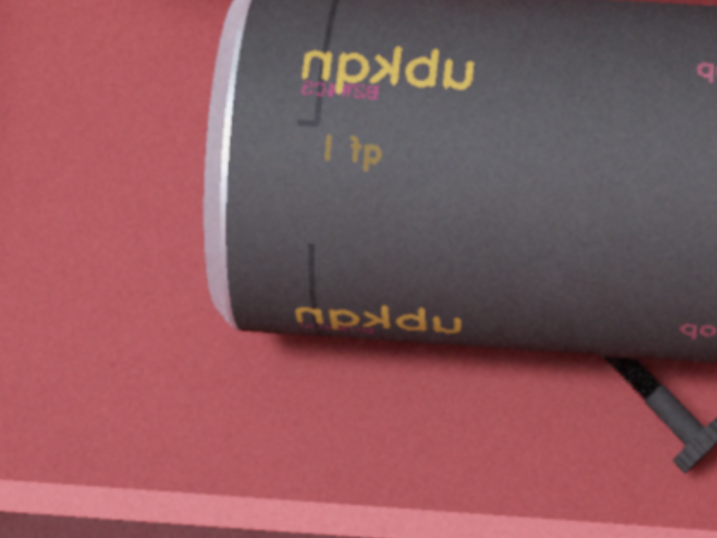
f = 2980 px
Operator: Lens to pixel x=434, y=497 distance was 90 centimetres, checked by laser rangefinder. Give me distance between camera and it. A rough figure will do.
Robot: 90 centimetres
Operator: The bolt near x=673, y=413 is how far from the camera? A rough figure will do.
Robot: Around 88 centimetres
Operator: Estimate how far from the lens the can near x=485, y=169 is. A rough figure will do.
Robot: Around 81 centimetres
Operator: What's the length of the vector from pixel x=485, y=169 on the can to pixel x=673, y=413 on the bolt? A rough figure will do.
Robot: Around 12 centimetres
